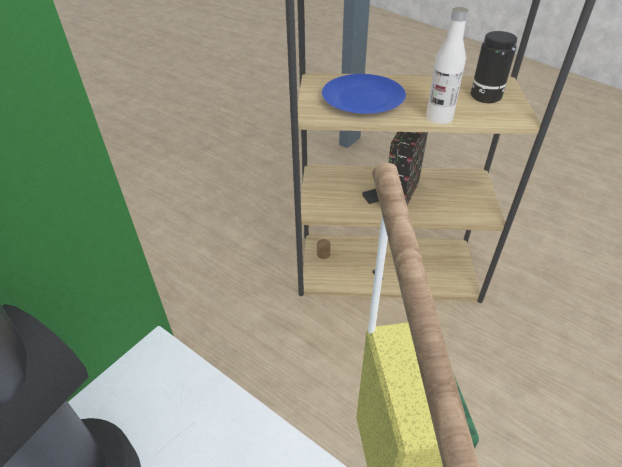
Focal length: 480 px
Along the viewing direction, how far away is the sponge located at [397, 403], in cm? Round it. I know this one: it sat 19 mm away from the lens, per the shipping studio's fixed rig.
That 19 mm doesn't fit this picture. I'd estimate 19 cm.

